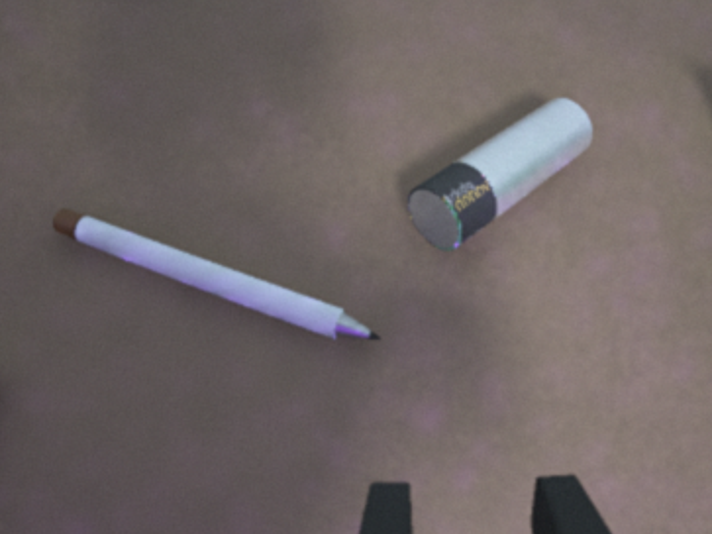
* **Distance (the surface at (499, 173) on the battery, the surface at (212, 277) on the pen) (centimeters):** 8.6
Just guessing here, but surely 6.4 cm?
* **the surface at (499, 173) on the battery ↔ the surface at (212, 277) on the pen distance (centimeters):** 8.6
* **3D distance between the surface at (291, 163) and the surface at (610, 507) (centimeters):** 14.2
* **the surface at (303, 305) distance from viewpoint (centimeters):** 16.3
